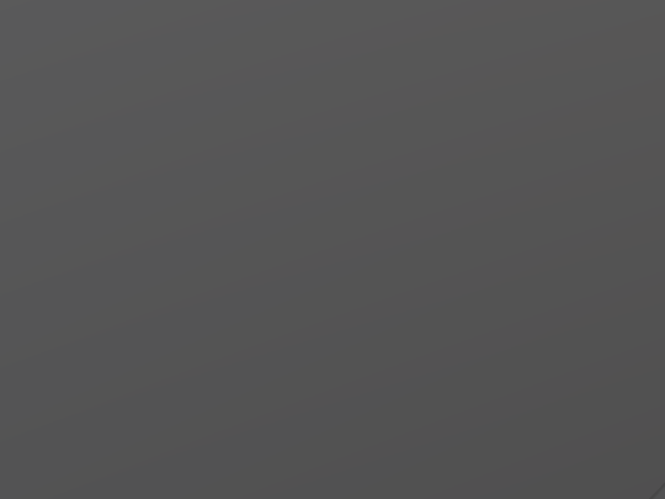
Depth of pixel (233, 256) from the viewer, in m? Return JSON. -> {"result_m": 0.881}
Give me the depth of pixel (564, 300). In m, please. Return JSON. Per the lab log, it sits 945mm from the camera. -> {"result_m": 0.945}
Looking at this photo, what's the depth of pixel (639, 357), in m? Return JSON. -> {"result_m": 0.966}
